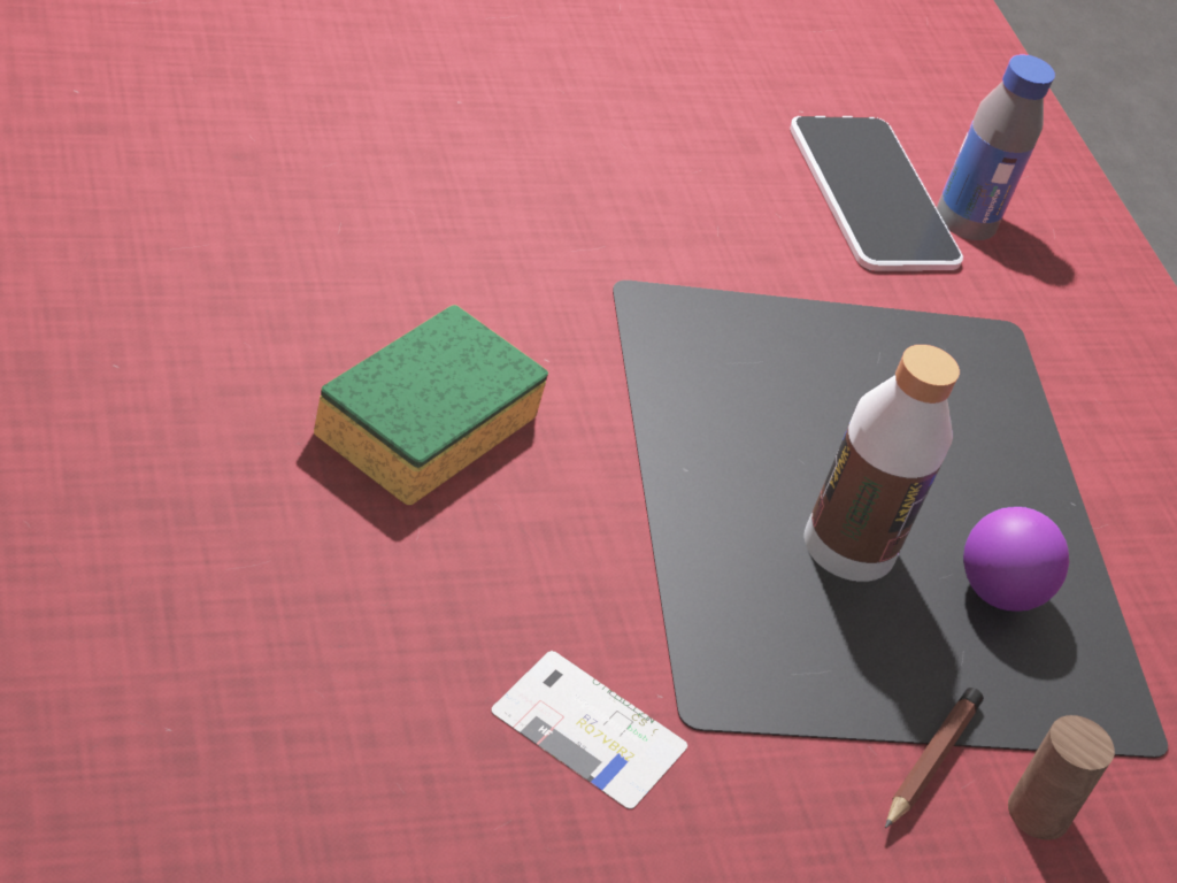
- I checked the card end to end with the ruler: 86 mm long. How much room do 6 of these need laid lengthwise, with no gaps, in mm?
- 516 mm
